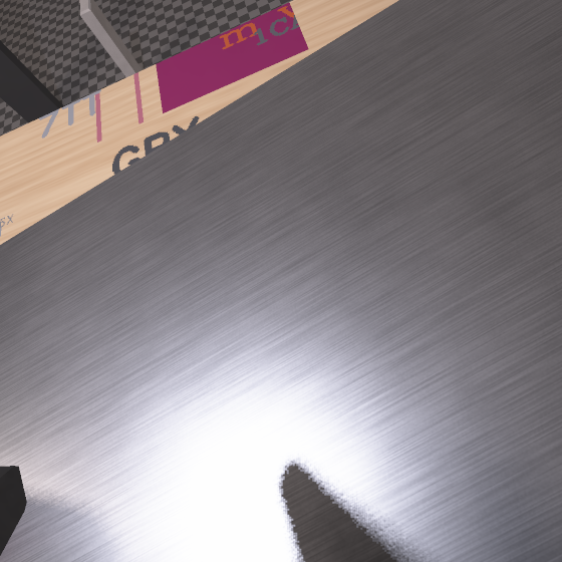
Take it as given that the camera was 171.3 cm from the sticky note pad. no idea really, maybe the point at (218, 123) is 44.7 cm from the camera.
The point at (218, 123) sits 22.2 cm from the camera.
